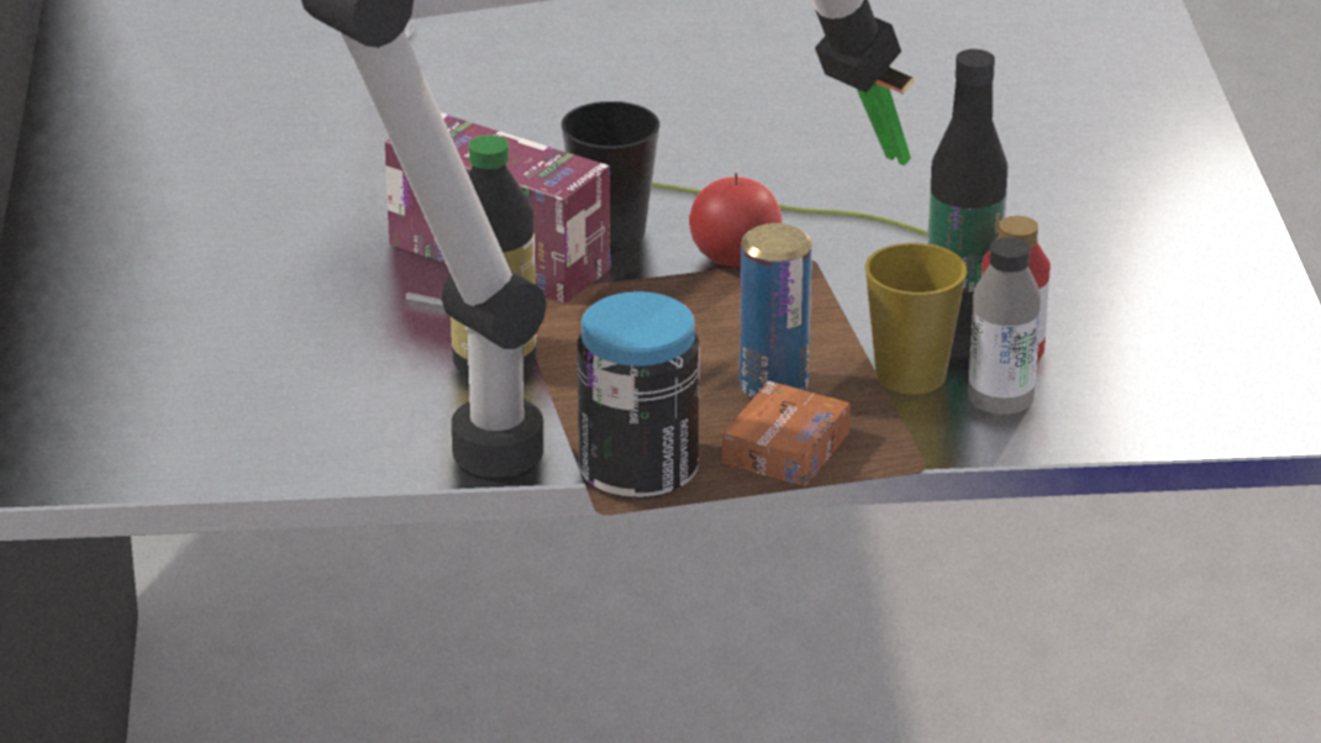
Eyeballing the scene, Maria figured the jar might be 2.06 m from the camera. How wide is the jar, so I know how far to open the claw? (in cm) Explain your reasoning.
Depth ≈ 252.2 cm
Endpoints: (578, 395), (698, 395)
Size in pixels = 698 - 578 = 120 px
Focal length ≈ 3480 px
Physical size = depth · size in pixels / focal length = 252.2 · 120 / 3480 = 8.7 cm
